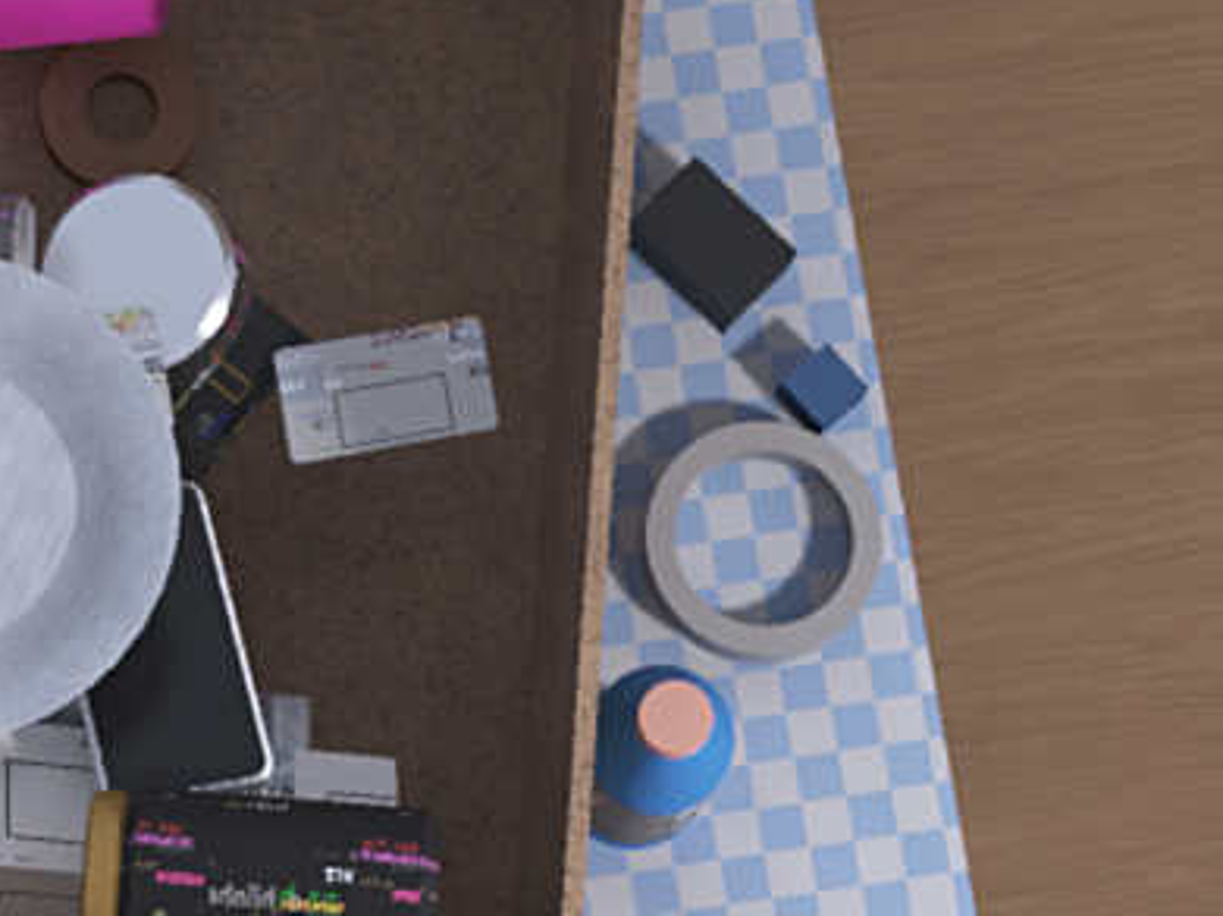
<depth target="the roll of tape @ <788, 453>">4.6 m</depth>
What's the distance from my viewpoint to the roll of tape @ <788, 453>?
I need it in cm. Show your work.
Distance from the camera = 460.0 cm (as stated)
So the depth is 460.0 cm.
